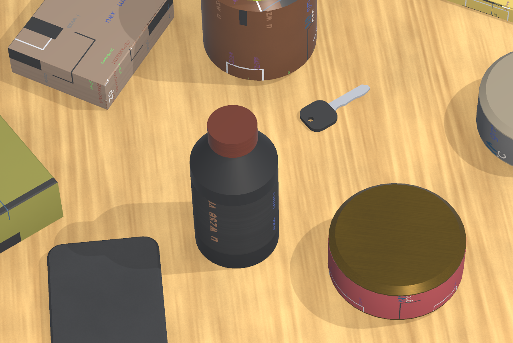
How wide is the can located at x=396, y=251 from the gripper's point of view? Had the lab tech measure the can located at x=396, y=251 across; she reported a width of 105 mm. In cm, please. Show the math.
True size ≈ 10.5 cm, as given
No estimate is needed, so the answer is 10.5 cm.
